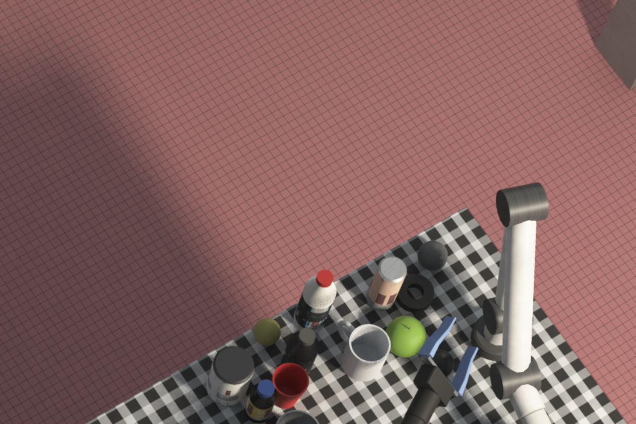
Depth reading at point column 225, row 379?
4.6 metres
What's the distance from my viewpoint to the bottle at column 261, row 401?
4.6 metres
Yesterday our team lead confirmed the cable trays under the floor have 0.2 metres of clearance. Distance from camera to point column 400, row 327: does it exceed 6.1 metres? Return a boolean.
false
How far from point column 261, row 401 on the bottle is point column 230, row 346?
0.1 metres
